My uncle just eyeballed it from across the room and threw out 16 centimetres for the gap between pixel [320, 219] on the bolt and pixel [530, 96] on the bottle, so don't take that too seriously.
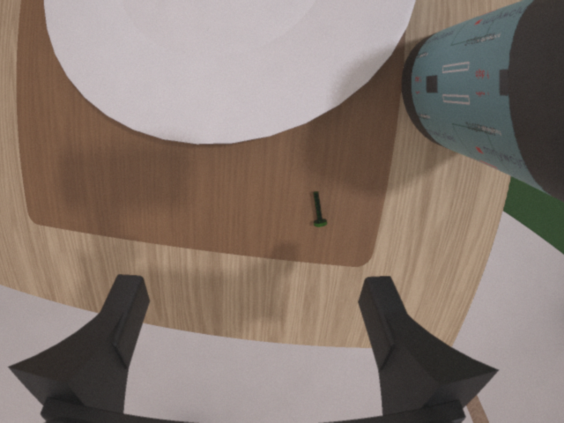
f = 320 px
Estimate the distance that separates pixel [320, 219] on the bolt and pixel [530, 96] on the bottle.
12.2 centimetres
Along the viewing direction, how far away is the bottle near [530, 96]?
5.5 centimetres
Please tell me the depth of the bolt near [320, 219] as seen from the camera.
16.7 centimetres
